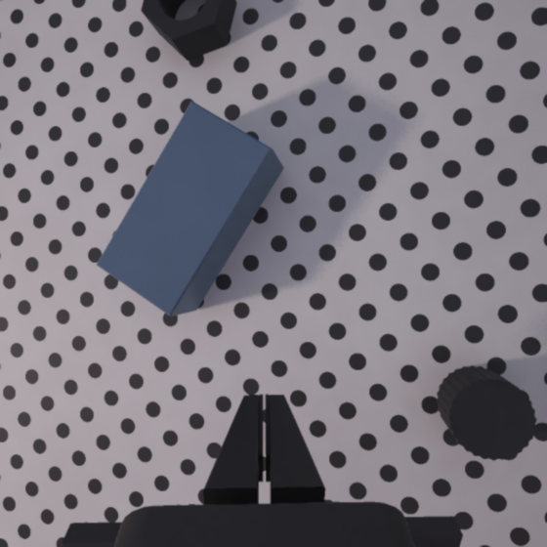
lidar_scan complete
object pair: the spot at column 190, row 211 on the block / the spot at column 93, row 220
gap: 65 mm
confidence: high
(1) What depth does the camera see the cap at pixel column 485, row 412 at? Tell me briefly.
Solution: Depth: 145 mm.
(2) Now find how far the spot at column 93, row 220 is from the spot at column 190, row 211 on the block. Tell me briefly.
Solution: No need to estimate: it's 65 mm.
